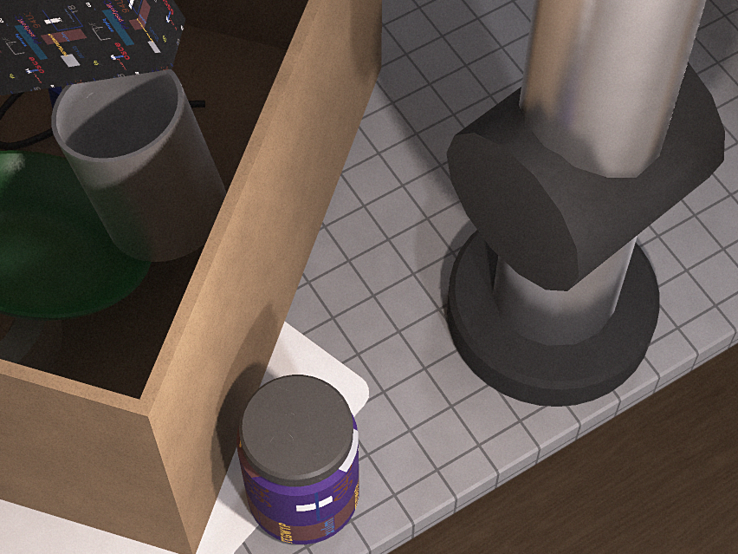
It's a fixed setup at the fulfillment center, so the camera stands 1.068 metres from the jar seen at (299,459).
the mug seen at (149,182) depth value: 1.133 metres.
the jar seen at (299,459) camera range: 1.068 metres.
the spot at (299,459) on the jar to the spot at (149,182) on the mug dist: 0.242 metres.
